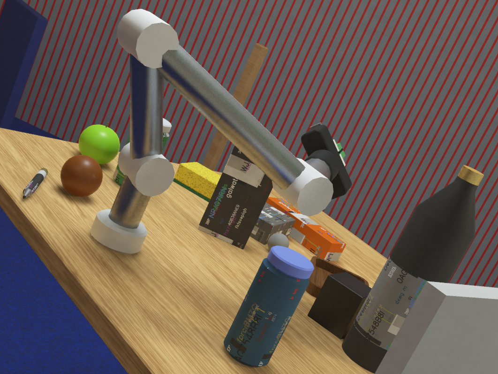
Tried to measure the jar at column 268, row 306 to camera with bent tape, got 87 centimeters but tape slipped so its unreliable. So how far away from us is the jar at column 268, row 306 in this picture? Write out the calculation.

True size ~ 6.1 cm
Opposite edges: (245, 295), (291, 318)
Apparent size = sqrt((291 - 245)**2 + (318 - 295)**2) = 51 px
Focal length ~ 770 px
Distance = focal length * true size / apparent size = 770 * 6.1 / 51 = 92.1 cm
